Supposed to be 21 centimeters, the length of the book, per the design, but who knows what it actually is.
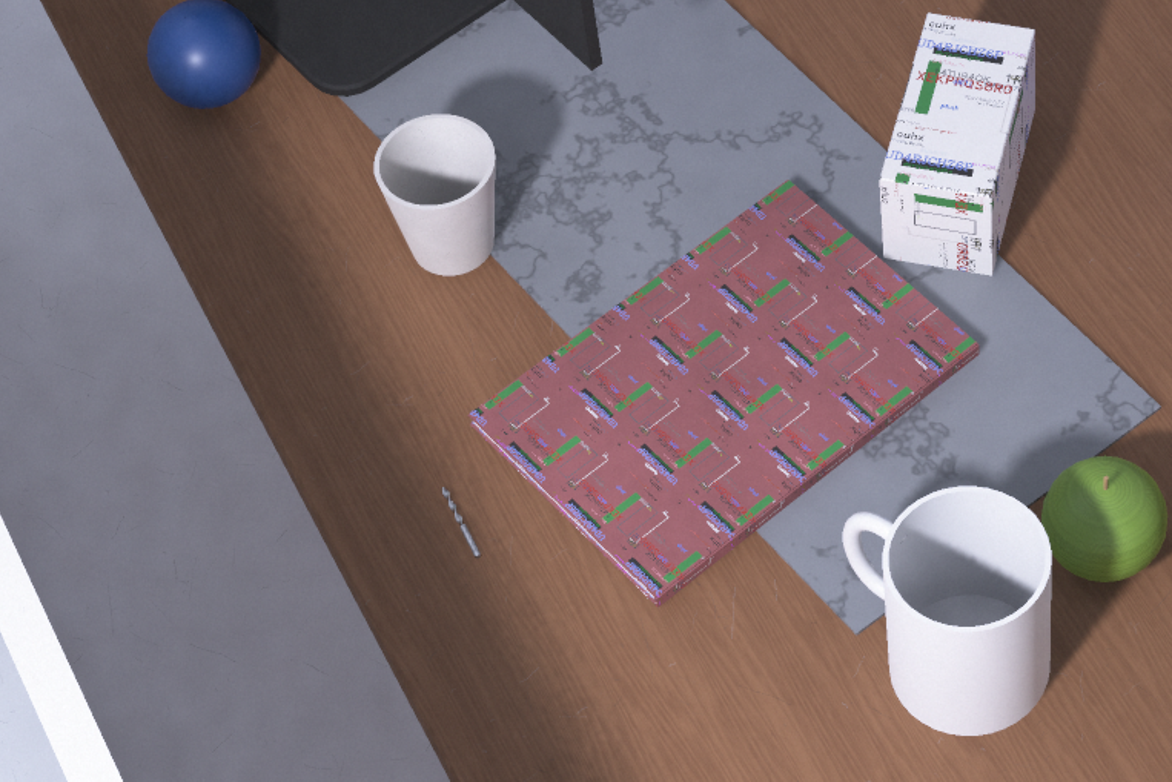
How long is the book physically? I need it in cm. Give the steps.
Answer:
Distance from the camera ≈ 190.7 cm
Opposite edges: (561, 512), (881, 260)
Size in pixels = √((881 − 561)² + (512 − 260)²) = 407 px
Focal length ≈ 3370 px
Physical size = distance from the camera × size in pixels / focal length = 190.7 × 407 / 3370 = 23.0 cm
